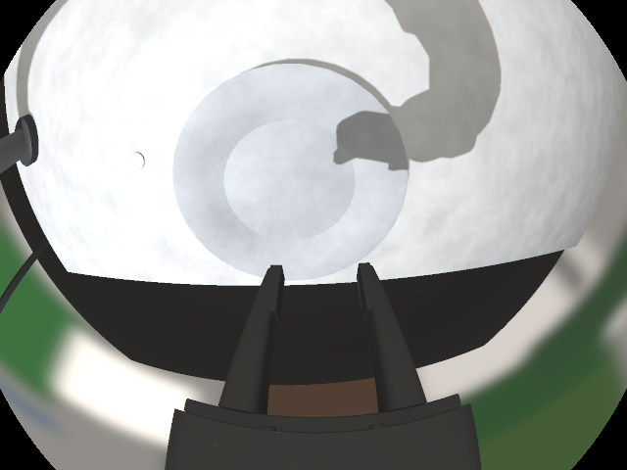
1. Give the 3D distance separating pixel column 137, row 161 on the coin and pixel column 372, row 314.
265 millimetres
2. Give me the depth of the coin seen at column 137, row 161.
175 millimetres
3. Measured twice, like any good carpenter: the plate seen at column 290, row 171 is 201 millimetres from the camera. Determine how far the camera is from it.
201 millimetres
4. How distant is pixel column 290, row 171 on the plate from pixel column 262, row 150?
34 millimetres
